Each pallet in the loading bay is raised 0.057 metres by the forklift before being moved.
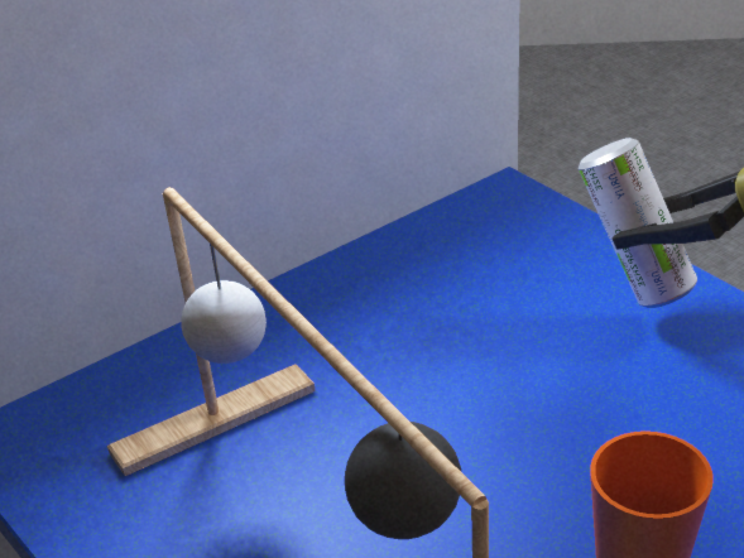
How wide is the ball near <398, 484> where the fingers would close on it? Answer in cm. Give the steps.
Depth ≈ 60.4 cm
Opposite edges: (352, 449), (431, 530)
Apparent size = √((431 - 352)² + (530 - 449)²) = 113 px
Focal length ≈ 1160 px
Real size = depth · apparent size / focal length = 60.4 · 113 / 1160 = 5.9 cm
